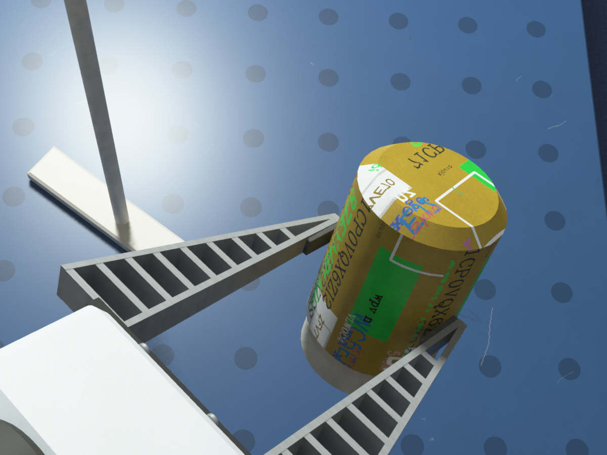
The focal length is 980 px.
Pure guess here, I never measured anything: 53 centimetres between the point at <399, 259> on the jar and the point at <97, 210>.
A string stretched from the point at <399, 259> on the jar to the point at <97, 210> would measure 41 centimetres.
